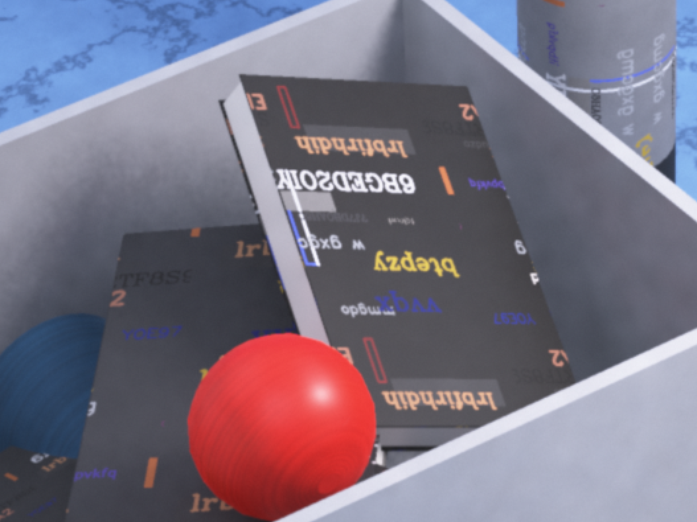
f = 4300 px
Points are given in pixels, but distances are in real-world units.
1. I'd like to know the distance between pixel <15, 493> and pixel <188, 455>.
approximately 10 cm
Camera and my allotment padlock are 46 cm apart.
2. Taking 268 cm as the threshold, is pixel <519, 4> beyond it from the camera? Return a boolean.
false
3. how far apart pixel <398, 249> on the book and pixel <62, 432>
approximately 17 cm
